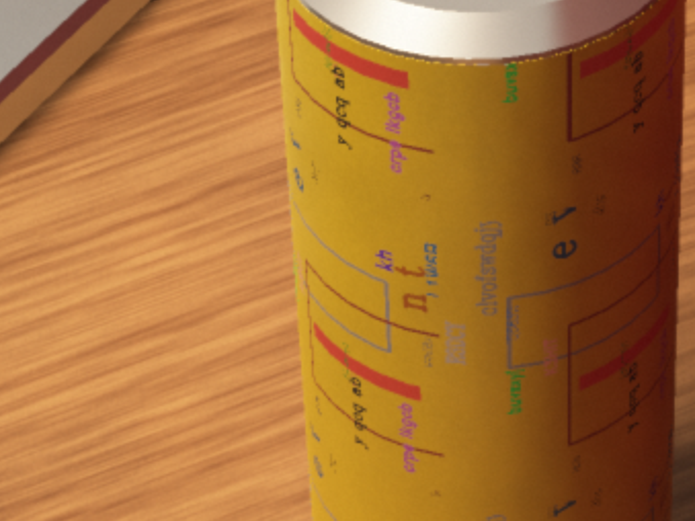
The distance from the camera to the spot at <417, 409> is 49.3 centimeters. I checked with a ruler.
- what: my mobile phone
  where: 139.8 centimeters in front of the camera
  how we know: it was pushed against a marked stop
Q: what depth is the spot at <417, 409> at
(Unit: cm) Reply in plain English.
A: The spot at <417, 409> sits 49.3 centimeters from the camera.
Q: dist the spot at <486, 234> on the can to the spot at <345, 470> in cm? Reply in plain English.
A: From the spot at <486, 234> on the can to the spot at <345, 470> it is 5.8 centimeters.
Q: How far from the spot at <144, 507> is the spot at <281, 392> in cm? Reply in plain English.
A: Measured in 3D, the distance from the spot at <281, 392> to the spot at <144, 507> is 3.2 centimeters.
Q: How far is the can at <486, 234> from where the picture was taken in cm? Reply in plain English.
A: The z-distance from the camera to the can at <486, 234> is 46.8 centimeters.
